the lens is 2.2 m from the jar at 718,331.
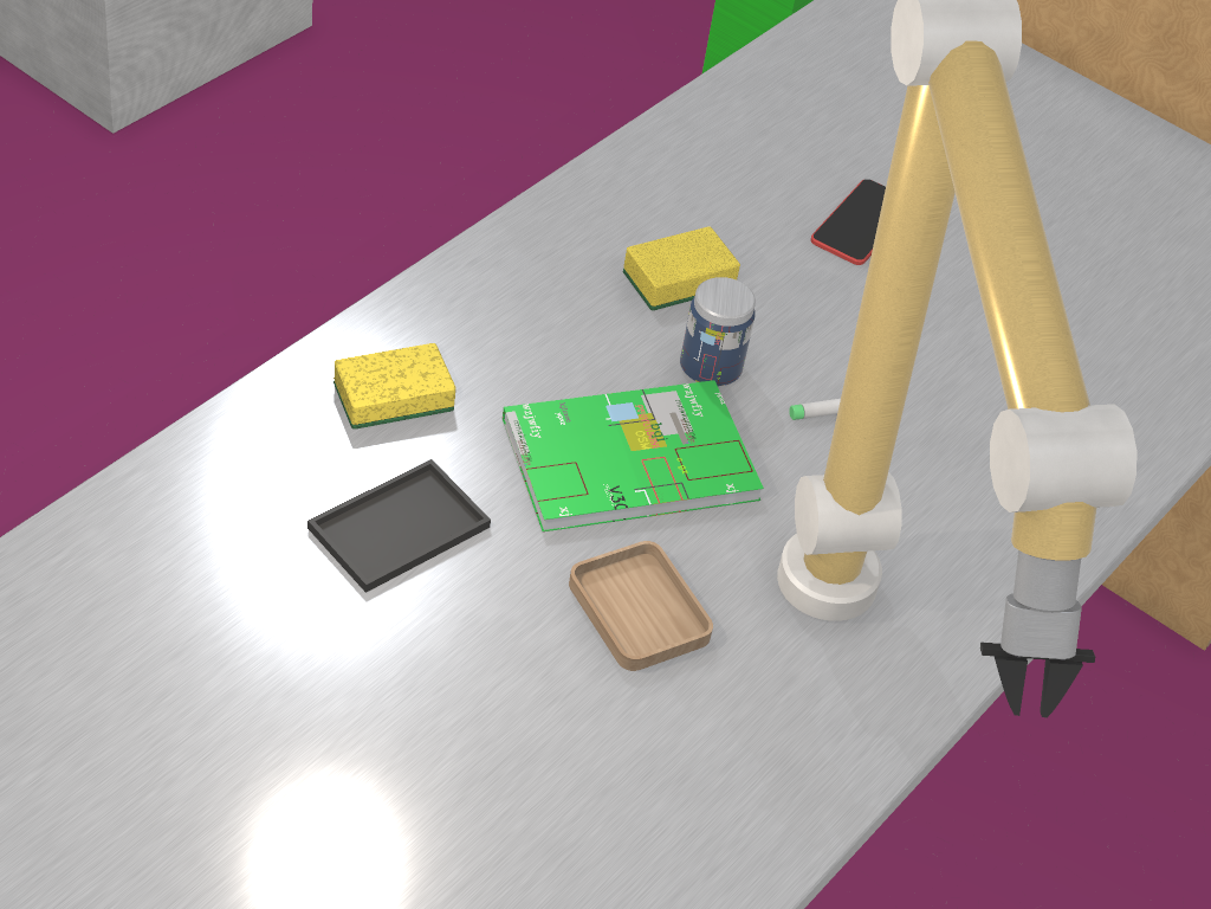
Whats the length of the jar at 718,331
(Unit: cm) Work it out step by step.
Distance = 220.0 cm (from the question)
Opposite edges: (708, 380), (729, 278)
Span in pixels = sqrt((729 - 708)^2 + (380 - 278)^2) = 104 px
Focal length: about 2120 px
Physical span = distance * span in pixels / focal length = 220.0 * 104 / 2120 = 10.8 cm
